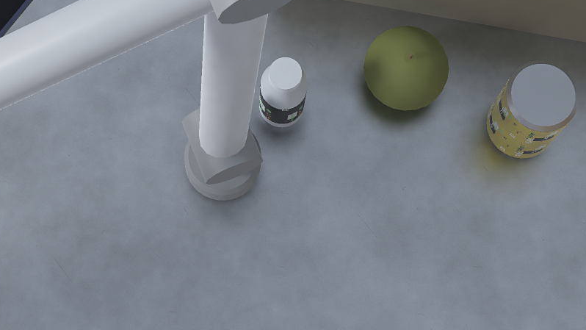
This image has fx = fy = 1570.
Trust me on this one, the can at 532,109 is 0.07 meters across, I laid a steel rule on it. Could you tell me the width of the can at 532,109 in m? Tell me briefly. From what you told me, 0.07 meters.
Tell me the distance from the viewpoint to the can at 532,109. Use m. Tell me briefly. 1.55 meters.
